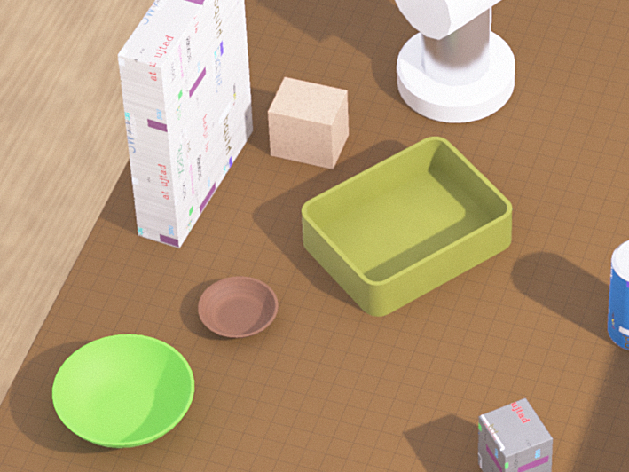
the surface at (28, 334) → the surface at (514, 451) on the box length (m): 1.21
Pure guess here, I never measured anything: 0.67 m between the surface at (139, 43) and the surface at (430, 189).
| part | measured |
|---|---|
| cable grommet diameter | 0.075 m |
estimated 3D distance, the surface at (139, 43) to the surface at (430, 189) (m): 0.43
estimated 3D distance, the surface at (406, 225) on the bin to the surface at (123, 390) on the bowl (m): 0.39
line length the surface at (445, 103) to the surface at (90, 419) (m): 0.6
